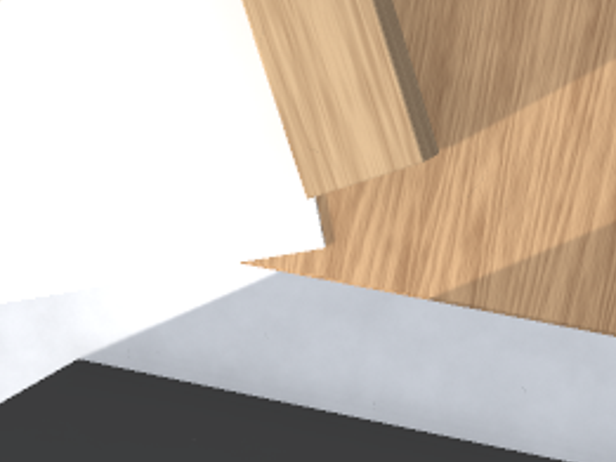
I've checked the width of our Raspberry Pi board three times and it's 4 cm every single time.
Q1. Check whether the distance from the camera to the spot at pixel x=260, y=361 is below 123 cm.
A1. yes

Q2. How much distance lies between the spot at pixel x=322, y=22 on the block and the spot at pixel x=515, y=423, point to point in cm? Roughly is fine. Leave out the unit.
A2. 77

